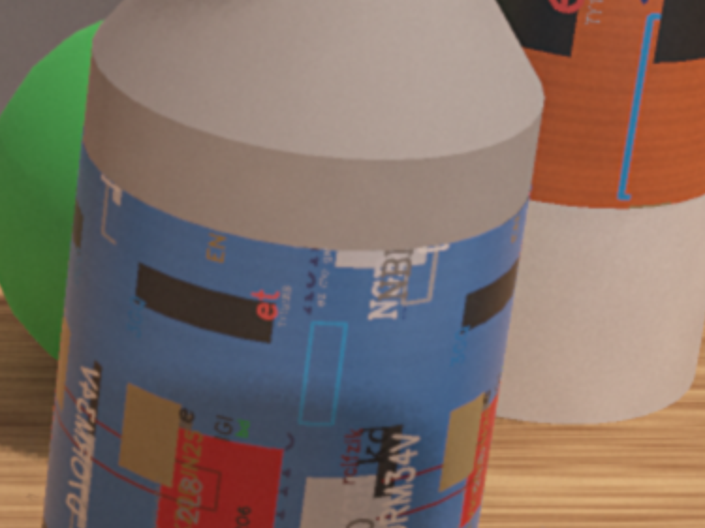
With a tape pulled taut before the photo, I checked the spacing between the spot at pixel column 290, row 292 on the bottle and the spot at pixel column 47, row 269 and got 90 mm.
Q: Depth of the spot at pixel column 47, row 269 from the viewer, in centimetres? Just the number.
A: 51.7
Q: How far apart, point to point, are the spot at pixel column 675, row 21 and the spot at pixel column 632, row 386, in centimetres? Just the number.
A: 5.7
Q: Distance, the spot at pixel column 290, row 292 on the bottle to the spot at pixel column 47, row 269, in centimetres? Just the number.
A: 9
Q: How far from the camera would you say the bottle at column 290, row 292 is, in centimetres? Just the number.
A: 43.4
